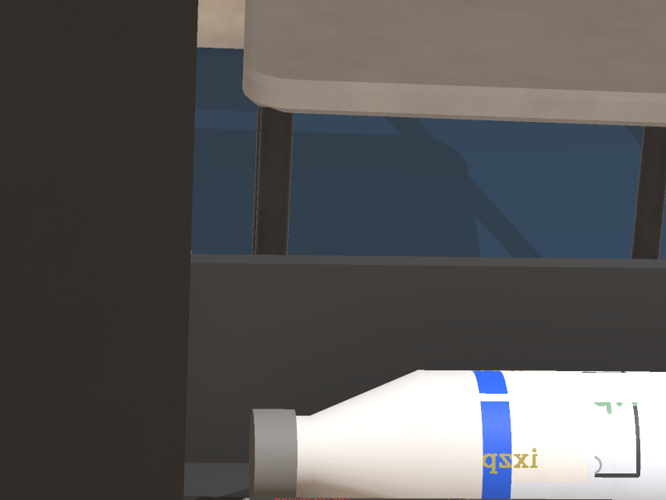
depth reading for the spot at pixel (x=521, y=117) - 248.8 centimetres.
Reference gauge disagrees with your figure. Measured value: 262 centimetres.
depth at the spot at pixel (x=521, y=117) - 262 centimetres.
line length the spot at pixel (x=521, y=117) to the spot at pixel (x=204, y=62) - 142.1 centimetres.
